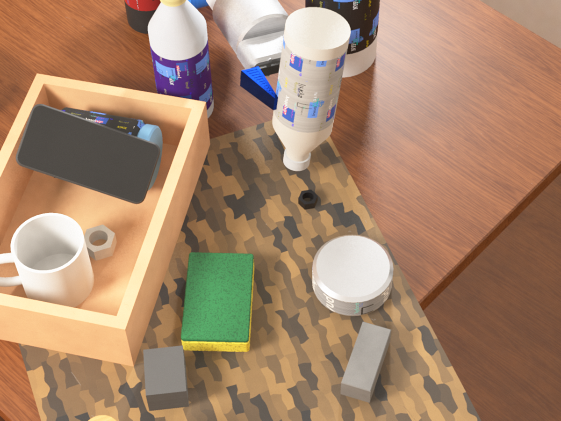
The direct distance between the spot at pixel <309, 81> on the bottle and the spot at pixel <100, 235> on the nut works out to 29.1 centimeters.
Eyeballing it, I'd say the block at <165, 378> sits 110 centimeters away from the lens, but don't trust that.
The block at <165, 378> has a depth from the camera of 118.7 centimeters.
